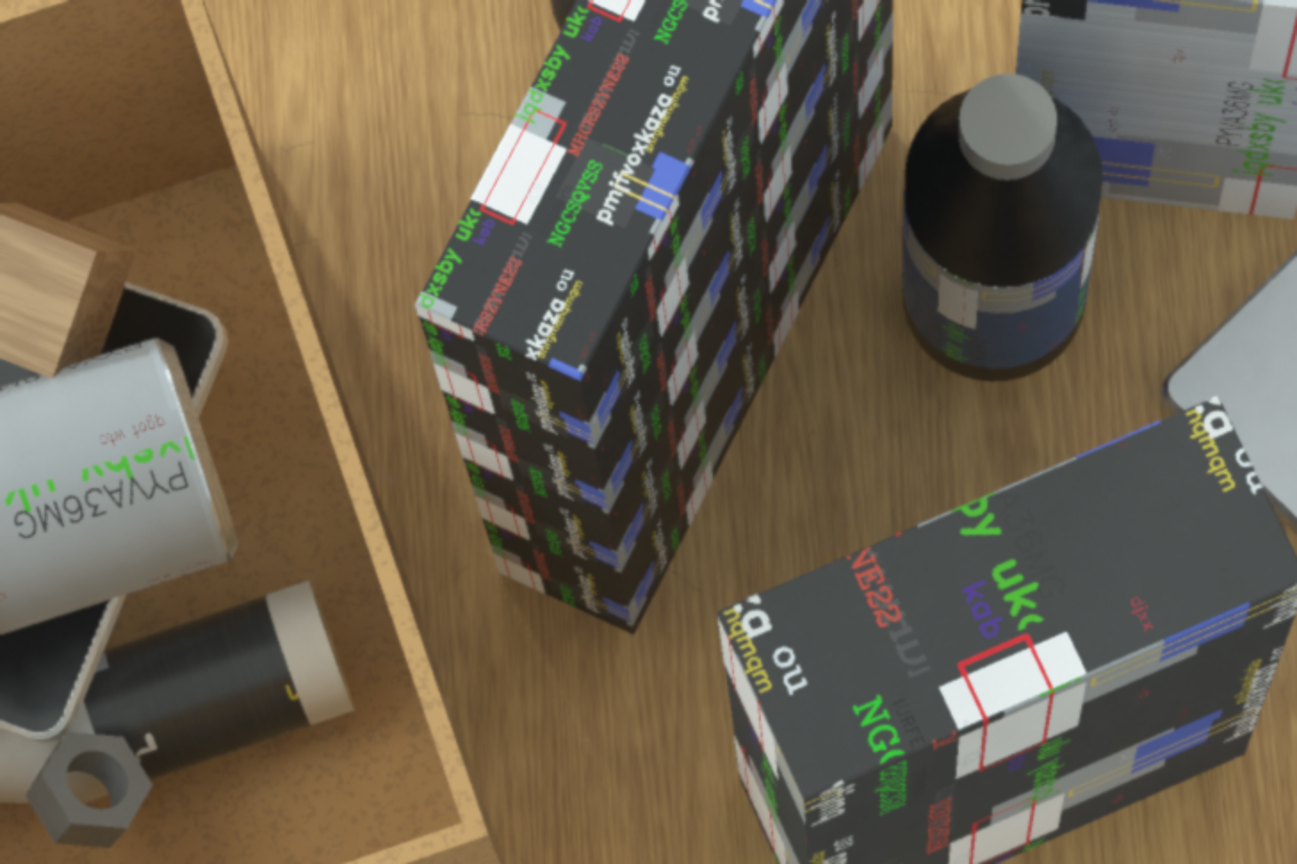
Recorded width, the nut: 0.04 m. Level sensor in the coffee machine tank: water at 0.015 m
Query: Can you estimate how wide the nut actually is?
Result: 0.04 m
